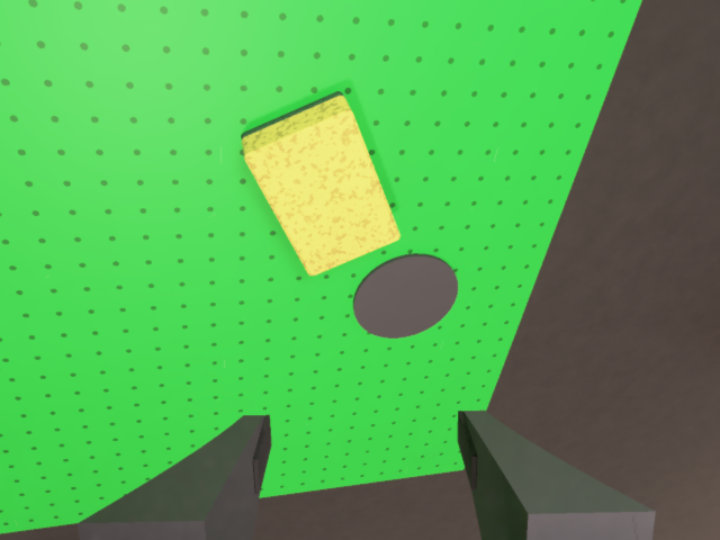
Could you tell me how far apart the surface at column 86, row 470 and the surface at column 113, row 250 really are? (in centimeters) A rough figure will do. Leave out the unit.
26

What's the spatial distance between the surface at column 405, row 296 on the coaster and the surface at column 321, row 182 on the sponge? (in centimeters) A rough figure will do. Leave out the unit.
16

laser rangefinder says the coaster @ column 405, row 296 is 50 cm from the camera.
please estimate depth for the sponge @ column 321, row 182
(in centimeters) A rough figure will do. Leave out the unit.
39

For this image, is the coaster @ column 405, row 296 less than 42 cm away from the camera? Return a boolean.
False

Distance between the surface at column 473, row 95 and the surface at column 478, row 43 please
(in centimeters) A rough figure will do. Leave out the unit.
3

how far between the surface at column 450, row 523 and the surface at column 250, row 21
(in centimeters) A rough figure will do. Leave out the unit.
240

